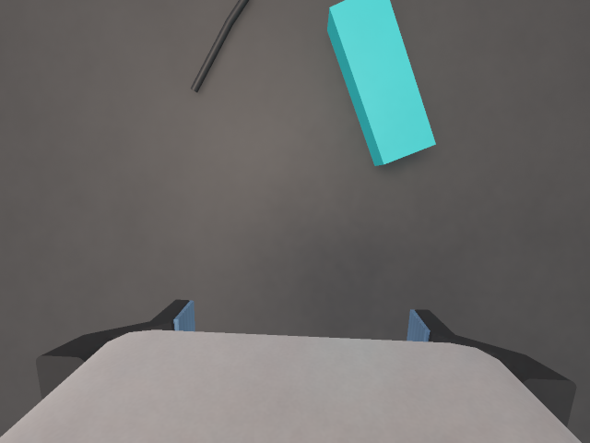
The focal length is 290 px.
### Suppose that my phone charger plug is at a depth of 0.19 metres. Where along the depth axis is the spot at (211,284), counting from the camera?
approximately 0.282 metres

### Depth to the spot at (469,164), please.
approximately 0.251 metres

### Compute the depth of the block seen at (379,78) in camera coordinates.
approximately 0.214 metres

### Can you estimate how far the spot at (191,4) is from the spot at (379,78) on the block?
approximately 0.173 metres

